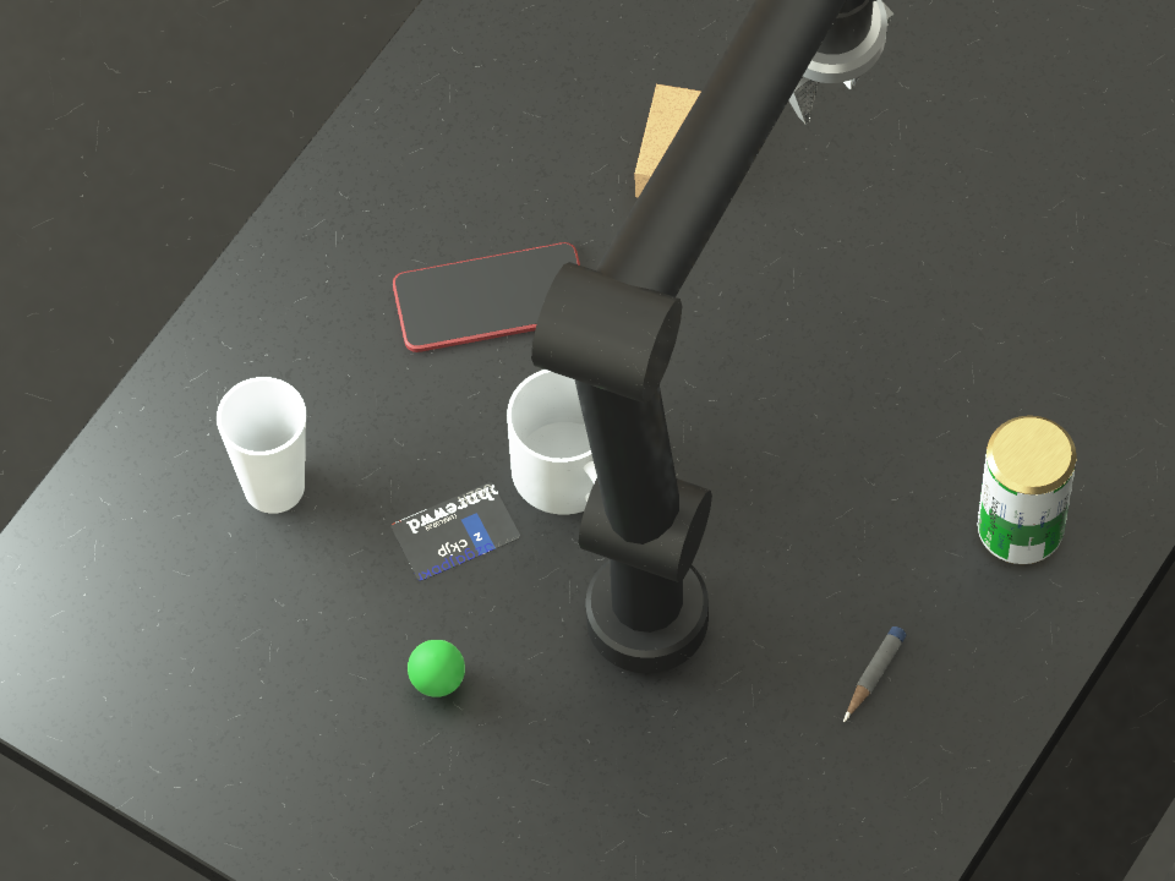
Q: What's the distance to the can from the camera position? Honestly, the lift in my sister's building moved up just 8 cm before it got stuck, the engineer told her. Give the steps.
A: Actual size ≈ 6.4 cm
Edge pixels: (983, 484), (1069, 495)
Size in the image = sqrt((1069 - 983)^2 + (495 - 484)^2) = 87 px
Focal length ≈ 4230 px
Distance = focal length * actual size / size in the image = 4230 * 6.4 / 87 = 311.2 cm
